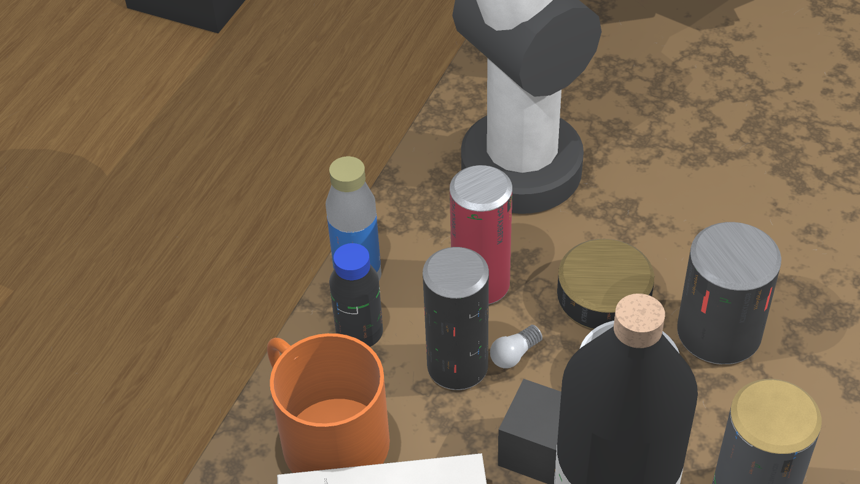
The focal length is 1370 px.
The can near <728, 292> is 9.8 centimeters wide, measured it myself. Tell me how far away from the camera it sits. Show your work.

Actual size = 9.8 cm, as given
Edges: (684, 282), (770, 304)
Apparent size = sqrt((770 - 684)^2 + (304 - 282)^2) = 89 px
Distance = focal length * actual size / apparent size = 1370 * 9.8 / 89 = 150.9 cm
